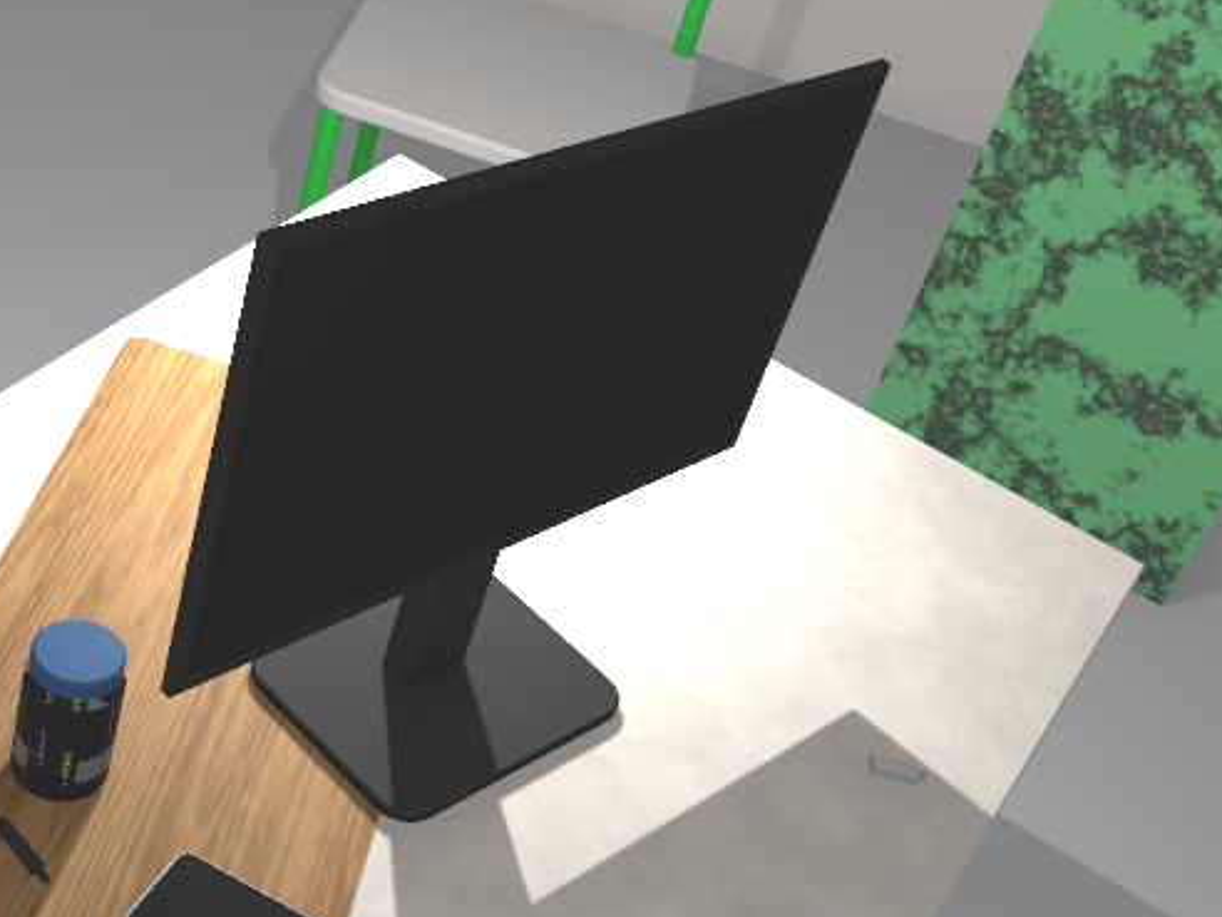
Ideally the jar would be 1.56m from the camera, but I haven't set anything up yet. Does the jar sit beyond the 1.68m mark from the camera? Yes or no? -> no
